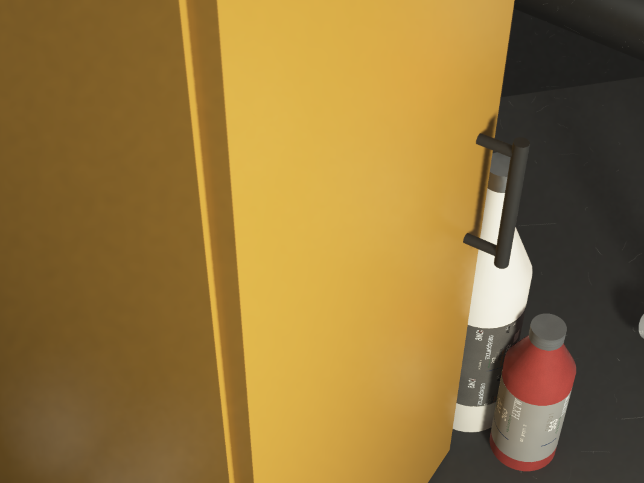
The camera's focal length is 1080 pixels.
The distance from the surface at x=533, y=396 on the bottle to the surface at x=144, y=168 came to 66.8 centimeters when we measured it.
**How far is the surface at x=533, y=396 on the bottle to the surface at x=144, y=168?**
66.8 centimeters

